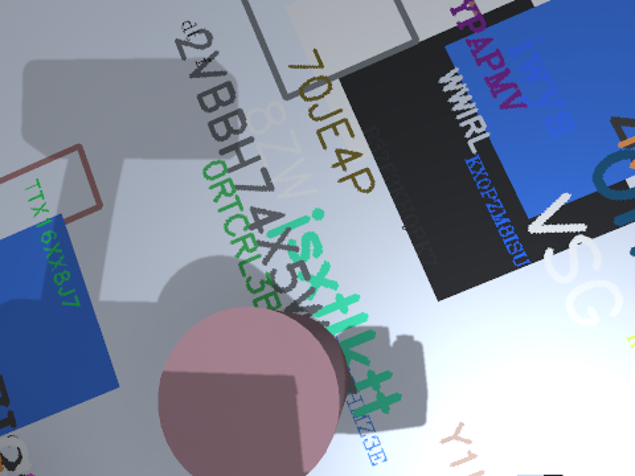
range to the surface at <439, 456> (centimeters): 18.6
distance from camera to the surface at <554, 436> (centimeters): 18.5
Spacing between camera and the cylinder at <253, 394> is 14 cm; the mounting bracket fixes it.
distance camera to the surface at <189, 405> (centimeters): 14.1
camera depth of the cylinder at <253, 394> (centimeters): 14
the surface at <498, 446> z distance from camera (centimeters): 19.3
